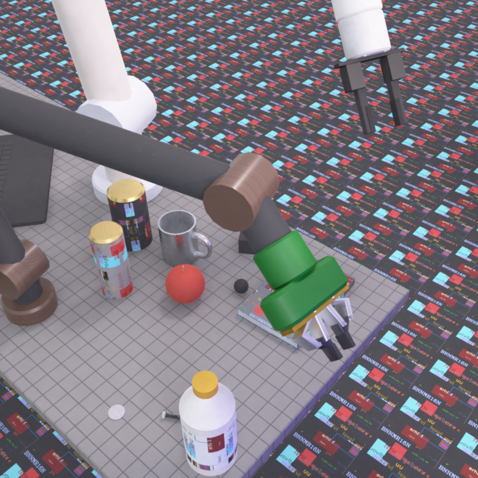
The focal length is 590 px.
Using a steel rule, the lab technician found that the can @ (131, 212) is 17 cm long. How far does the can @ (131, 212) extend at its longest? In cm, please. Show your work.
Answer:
True span = 17.0 cm (your figure)
No estimate is needed, so the answer is 17.0 cm.
